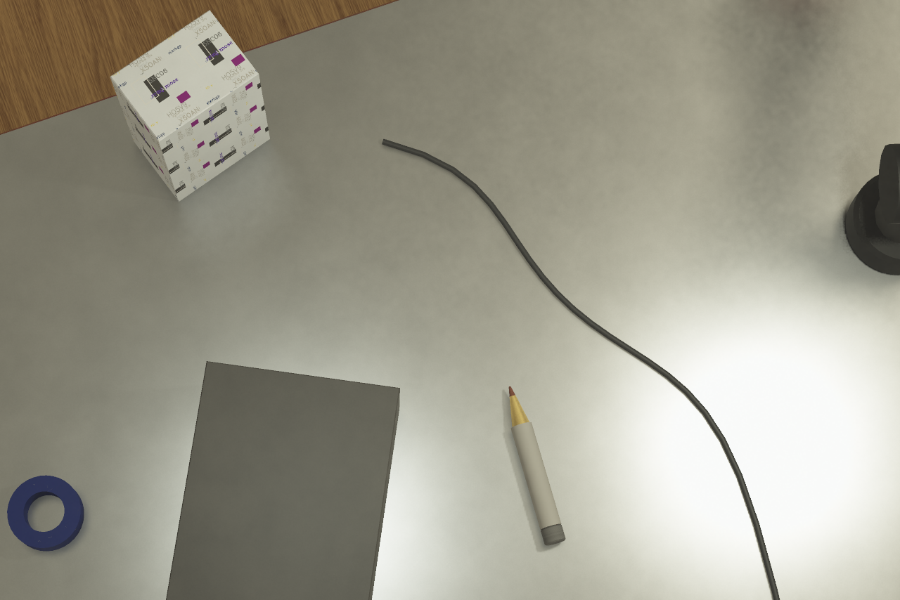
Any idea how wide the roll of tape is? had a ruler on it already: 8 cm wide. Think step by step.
Real span = 8.0 cm, as given
So the width is 8.0 cm.
